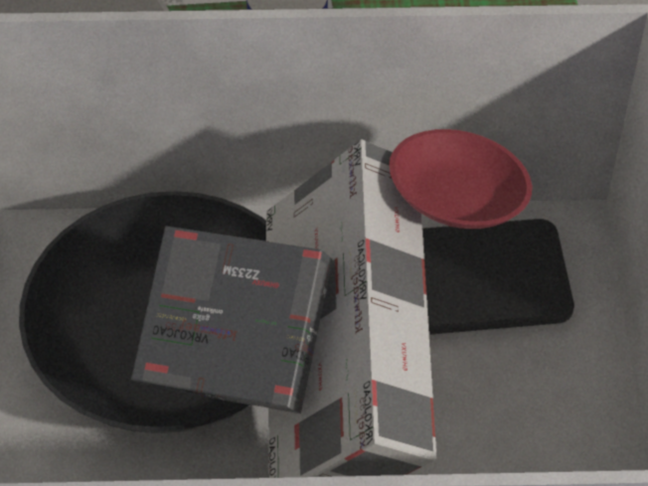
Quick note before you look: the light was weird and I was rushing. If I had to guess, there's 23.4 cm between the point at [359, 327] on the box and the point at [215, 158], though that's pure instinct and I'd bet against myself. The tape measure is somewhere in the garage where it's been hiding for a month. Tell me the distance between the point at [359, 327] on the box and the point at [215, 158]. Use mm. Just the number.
210
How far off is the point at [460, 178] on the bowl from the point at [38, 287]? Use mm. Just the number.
255
